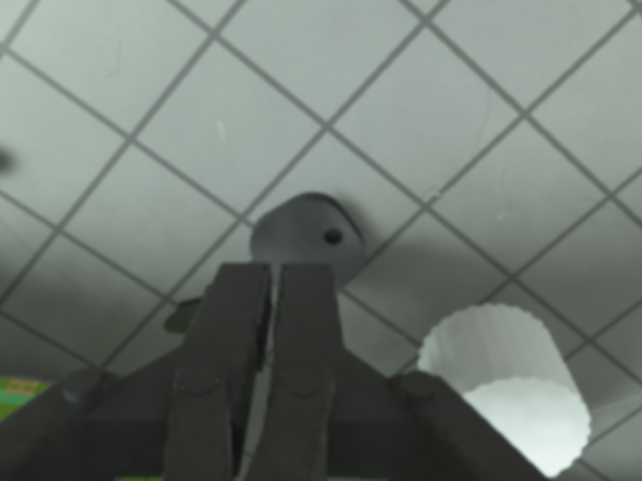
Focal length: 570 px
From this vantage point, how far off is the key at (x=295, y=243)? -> about 11.9 cm
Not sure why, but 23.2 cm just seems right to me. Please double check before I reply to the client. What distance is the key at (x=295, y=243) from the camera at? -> about 11.9 cm
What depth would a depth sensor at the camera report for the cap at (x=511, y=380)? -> about 11.3 cm
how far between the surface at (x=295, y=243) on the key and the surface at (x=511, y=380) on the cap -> about 4.9 cm
